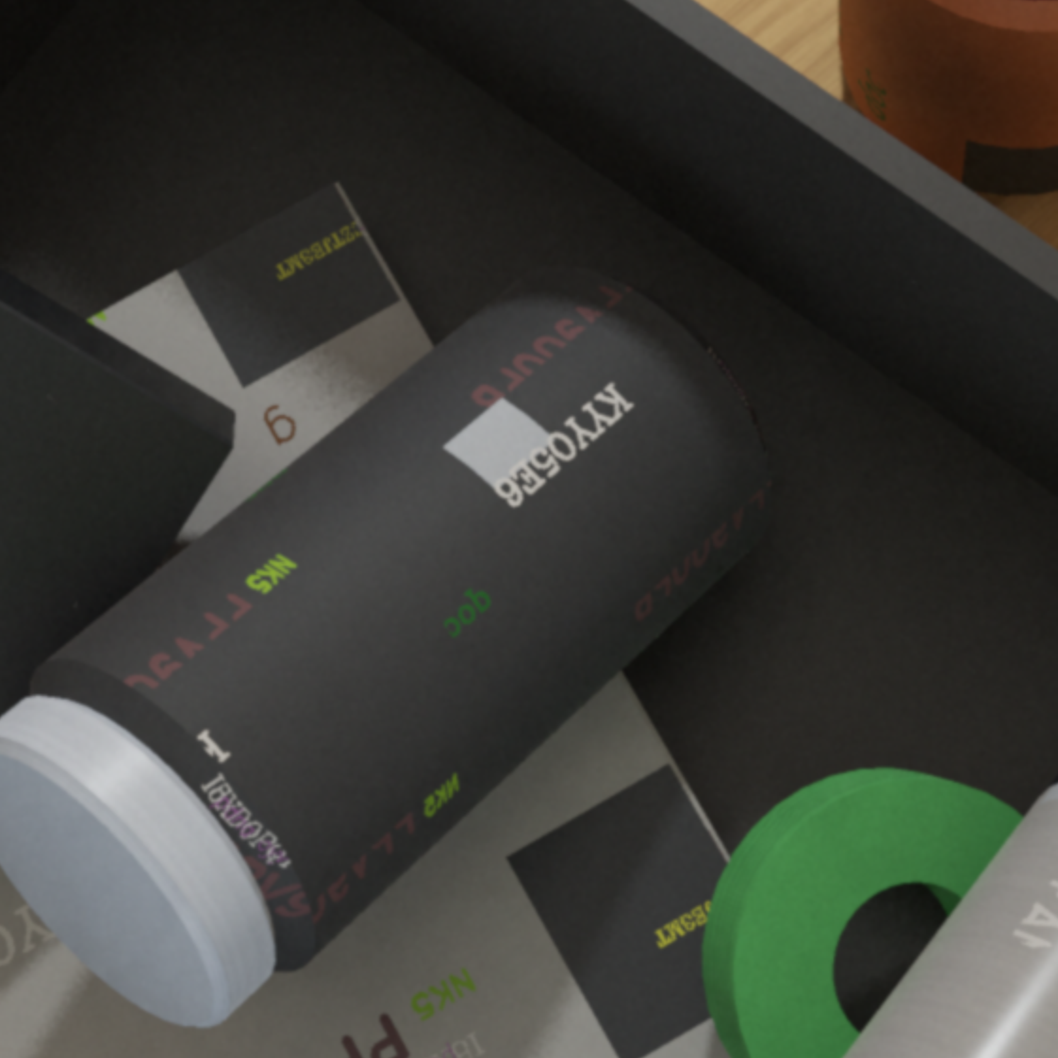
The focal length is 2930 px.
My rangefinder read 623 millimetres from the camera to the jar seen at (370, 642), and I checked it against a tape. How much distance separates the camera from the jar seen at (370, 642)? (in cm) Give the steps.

Depth = 62.3 cm (your figure)
There's nothing to calculate: the depth is 62.3 cm.
